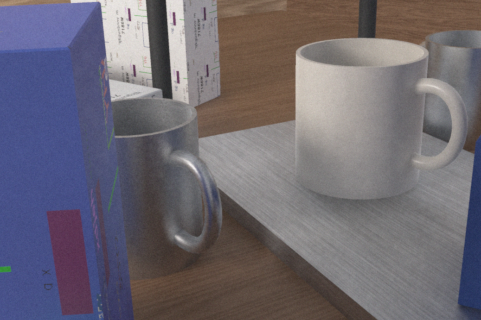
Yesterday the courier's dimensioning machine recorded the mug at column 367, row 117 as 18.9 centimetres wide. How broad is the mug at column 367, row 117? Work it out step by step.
Actual size = 18.9 cm (your figure)
Answer: 18.9 cm
